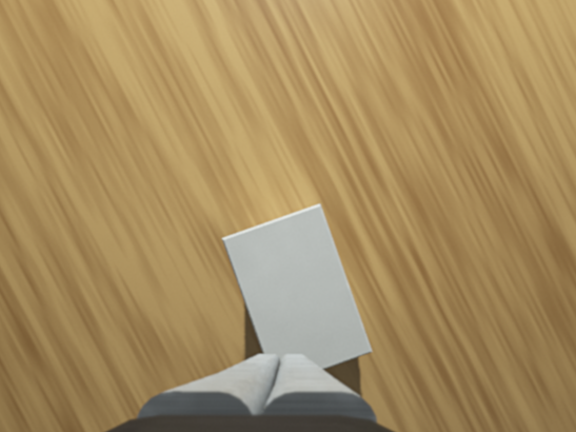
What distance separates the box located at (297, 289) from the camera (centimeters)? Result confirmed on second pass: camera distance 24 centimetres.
24 centimetres
